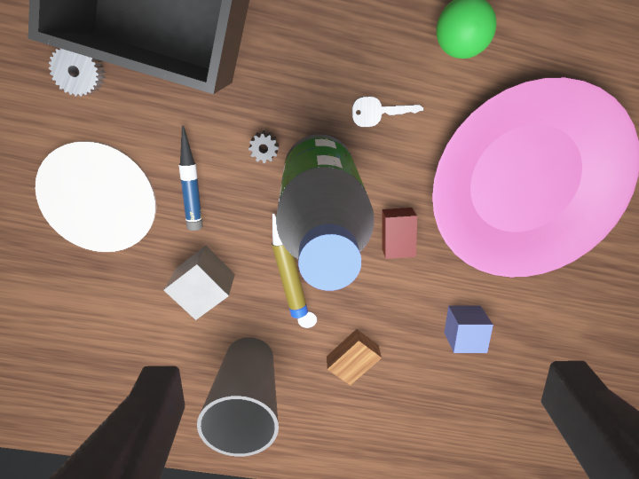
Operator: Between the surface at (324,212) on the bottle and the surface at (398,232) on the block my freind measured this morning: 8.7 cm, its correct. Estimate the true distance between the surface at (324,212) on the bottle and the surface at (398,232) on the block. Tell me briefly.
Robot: 8.7 cm
